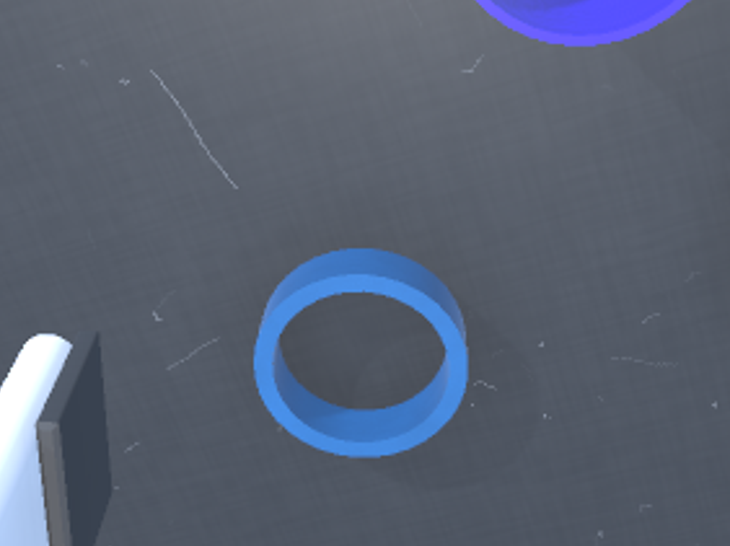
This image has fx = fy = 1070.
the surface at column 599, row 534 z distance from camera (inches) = 21
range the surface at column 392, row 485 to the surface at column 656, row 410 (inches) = 5
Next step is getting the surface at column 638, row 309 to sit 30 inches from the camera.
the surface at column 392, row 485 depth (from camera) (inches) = 21
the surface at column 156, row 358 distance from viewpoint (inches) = 20
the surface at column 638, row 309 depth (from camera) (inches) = 19
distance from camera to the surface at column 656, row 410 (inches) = 20
